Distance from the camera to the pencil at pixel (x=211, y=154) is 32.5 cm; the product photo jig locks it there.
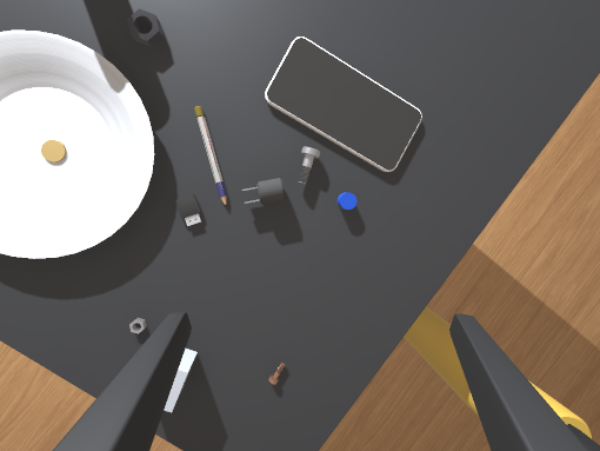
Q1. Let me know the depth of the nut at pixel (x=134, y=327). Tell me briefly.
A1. The nut at pixel (x=134, y=327) is at a depth of 33.9 cm.

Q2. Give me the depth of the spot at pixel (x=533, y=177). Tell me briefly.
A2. The spot at pixel (x=533, y=177) has a depth from the camera of 135.7 cm.

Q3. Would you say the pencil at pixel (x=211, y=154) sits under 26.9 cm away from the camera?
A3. no

